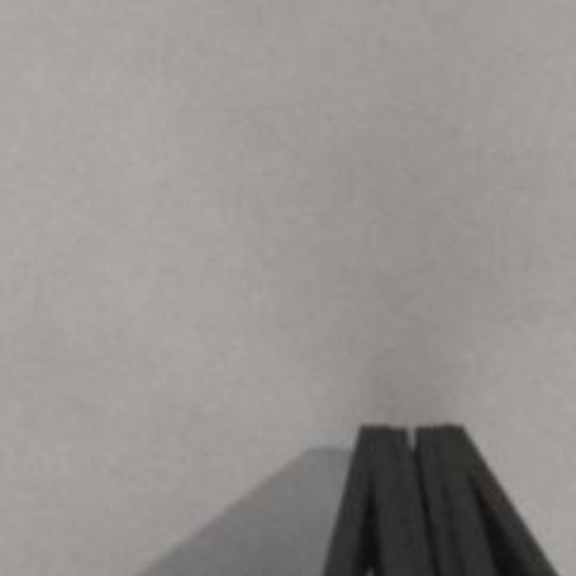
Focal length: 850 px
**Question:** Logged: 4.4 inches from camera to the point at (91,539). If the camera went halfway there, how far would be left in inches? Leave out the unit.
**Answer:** 2.2

